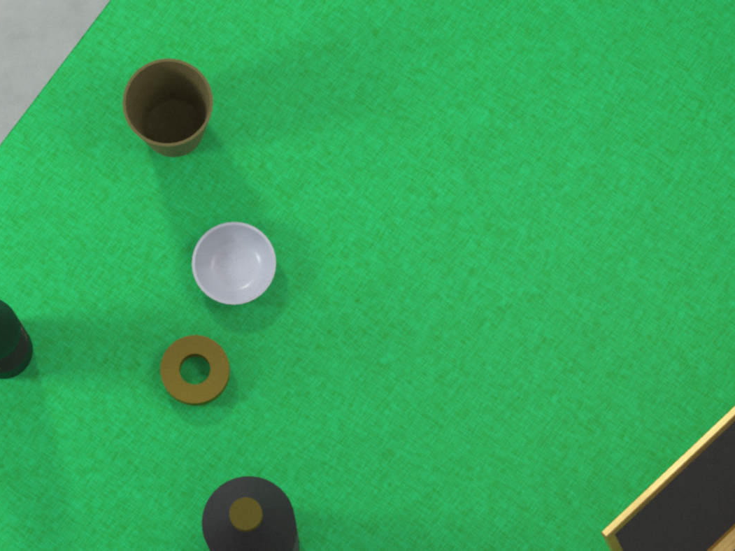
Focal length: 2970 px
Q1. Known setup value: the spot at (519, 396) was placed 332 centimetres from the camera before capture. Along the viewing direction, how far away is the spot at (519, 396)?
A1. 332 centimetres

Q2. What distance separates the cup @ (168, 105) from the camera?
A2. 338 centimetres

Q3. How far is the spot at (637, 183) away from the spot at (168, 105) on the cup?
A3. 54 centimetres

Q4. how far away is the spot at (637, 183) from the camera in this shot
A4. 337 centimetres

